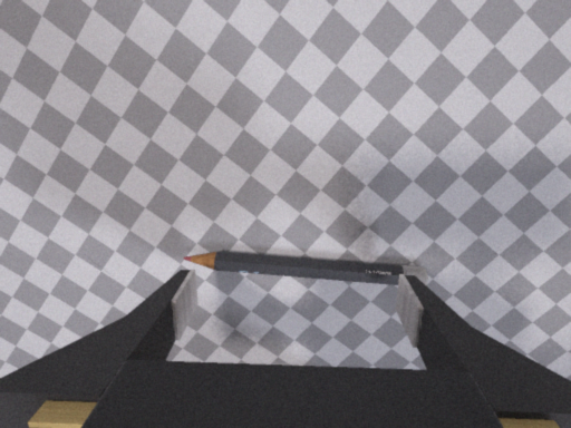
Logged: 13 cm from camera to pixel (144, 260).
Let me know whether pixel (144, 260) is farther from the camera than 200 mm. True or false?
False
